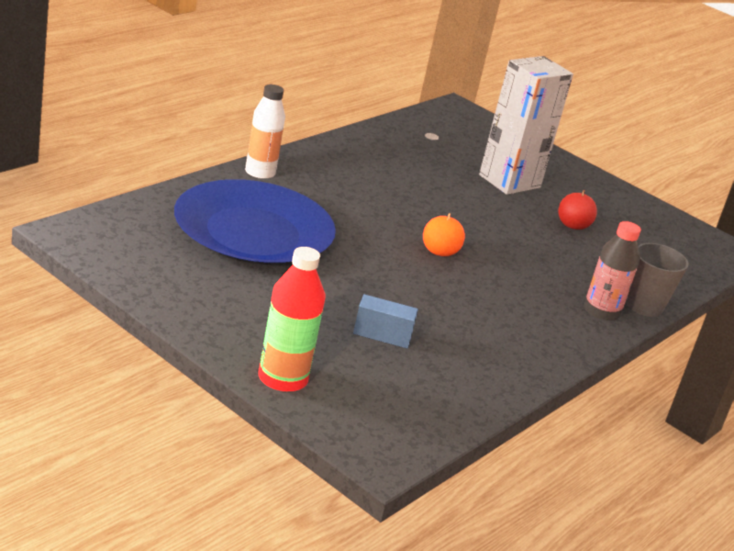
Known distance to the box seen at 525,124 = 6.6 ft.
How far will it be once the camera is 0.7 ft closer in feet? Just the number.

5.9

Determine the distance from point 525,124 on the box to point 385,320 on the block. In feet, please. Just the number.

1.7

